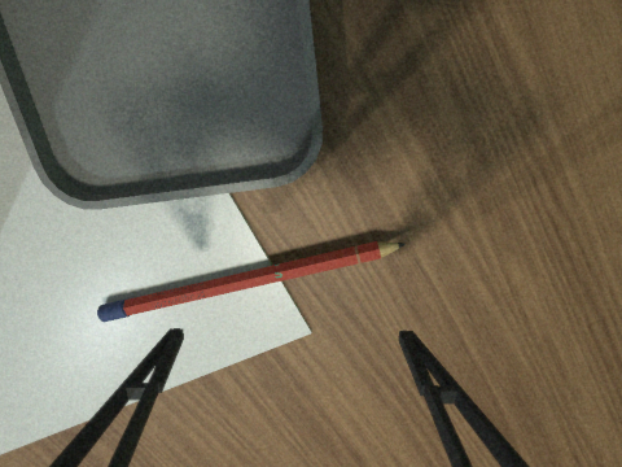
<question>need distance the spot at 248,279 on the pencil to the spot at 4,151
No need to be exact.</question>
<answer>approximately 12 centimetres</answer>
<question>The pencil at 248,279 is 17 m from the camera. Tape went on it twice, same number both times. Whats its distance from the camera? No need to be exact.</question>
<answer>17 m can't be right. It looks like about 17 centimetres.</answer>
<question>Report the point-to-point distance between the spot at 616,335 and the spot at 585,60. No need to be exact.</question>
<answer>approximately 13 centimetres</answer>
